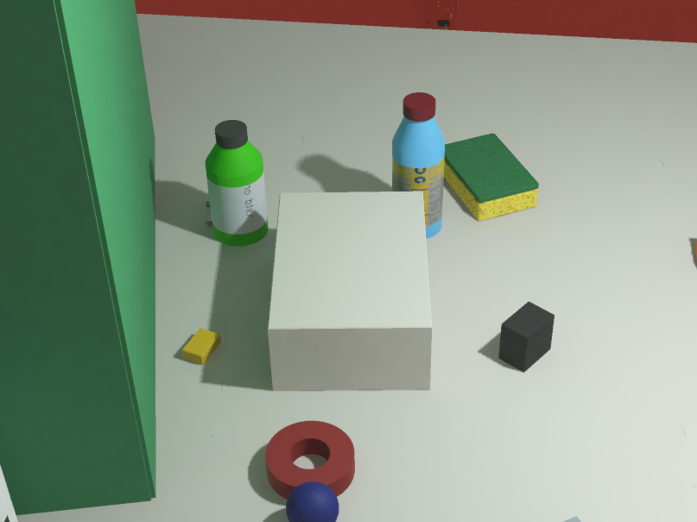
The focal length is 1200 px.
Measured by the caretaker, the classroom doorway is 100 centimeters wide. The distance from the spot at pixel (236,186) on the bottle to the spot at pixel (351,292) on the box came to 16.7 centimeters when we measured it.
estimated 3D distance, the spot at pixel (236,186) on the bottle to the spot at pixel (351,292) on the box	16.7 centimeters
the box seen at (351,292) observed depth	88.1 centimeters
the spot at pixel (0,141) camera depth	62.2 centimeters
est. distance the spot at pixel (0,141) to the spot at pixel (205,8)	208.9 centimeters
